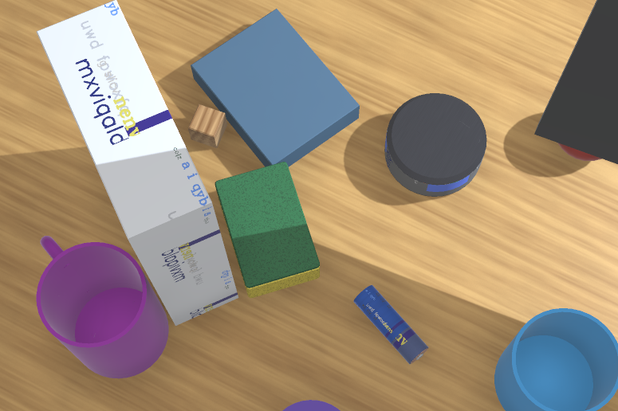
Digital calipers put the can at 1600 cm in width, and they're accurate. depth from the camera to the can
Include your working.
1600 cm can't be right, so I'll go by the picture.
Real size: about 8.3 cm
Edges: (387, 132), (483, 156)
Apparent size = sqrt((483 - 387)^2 + (156 - 132)^2) = 99 px
Focal length: about 990 px
Distance = focal length * real size / apparent size = 990 * 8.3 / 99 = 83.0 cm
